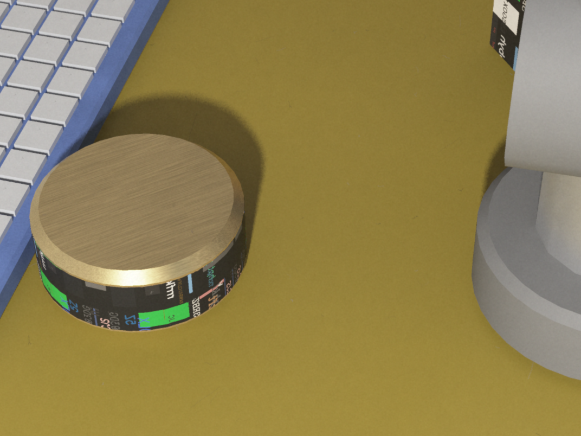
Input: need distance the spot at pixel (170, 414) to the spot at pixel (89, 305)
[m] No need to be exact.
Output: 0.05 metres
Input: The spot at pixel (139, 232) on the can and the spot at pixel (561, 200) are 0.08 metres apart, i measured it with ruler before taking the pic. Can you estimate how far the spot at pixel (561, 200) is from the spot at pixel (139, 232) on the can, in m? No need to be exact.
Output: 0.08 metres
